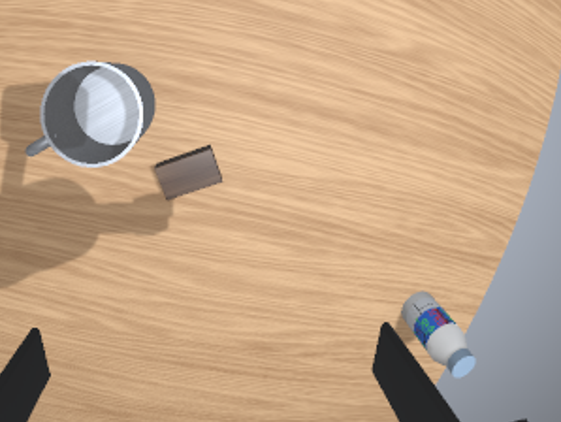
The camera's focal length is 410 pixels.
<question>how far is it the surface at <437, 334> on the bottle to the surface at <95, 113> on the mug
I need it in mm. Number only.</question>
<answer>418</answer>
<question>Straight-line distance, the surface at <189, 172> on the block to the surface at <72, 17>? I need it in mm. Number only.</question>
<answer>186</answer>
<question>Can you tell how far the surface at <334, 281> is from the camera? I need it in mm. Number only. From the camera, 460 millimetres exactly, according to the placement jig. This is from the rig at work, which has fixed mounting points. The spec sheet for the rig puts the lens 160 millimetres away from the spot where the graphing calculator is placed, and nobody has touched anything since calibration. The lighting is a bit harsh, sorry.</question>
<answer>460</answer>
